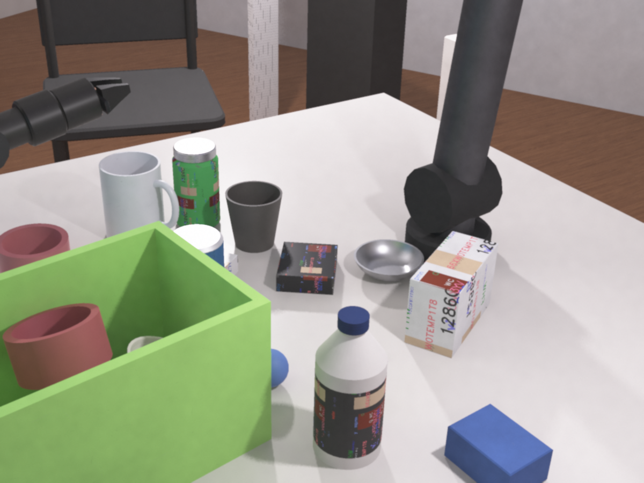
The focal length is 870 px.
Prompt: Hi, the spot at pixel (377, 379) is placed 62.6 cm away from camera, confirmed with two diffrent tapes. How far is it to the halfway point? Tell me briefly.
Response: It works out to 31.3 cm.

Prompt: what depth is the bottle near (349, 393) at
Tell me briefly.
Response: 62.3 cm.

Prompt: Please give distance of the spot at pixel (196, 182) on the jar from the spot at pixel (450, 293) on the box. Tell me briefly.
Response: It comes to 32.9 cm.

